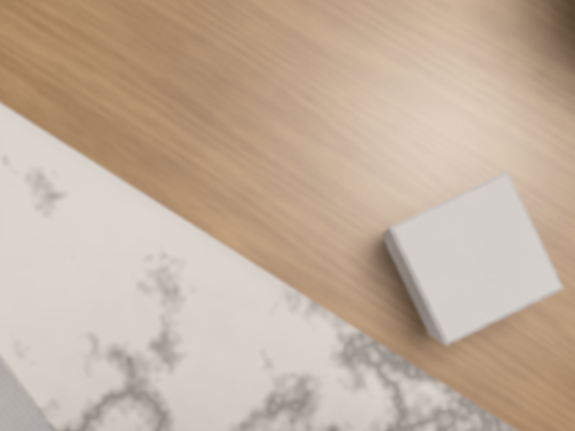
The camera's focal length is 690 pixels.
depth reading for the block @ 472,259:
195 mm
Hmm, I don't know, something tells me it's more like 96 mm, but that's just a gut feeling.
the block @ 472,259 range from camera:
195 mm
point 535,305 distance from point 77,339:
160 mm
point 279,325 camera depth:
238 mm
